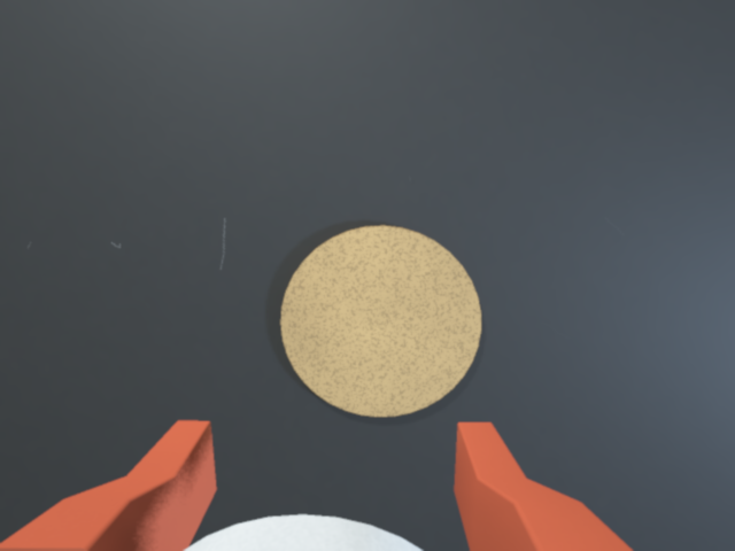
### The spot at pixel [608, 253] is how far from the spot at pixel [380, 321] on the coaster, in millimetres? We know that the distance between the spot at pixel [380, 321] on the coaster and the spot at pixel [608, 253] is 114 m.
That 114 m doesn't fit this picture. I'd estimate 114 mm.

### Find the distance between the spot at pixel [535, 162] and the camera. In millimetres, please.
203 mm

